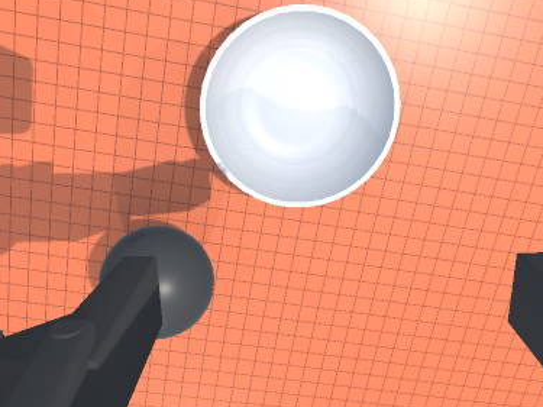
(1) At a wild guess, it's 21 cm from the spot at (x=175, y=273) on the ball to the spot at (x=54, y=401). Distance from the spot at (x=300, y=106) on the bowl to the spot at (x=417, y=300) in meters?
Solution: 0.157
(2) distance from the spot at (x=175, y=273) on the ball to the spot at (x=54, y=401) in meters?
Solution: 0.233
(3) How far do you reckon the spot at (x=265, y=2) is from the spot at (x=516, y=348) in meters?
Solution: 0.292
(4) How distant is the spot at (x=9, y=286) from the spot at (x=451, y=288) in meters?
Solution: 0.294
